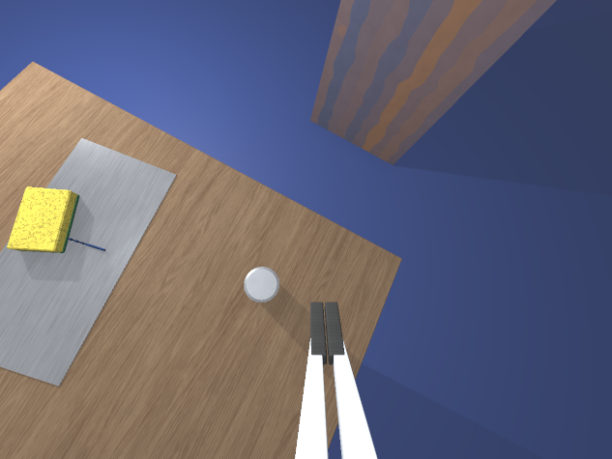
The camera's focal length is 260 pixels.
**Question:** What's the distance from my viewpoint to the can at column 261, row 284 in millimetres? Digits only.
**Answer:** 383

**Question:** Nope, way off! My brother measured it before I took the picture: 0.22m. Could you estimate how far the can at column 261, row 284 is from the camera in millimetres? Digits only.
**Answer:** 220

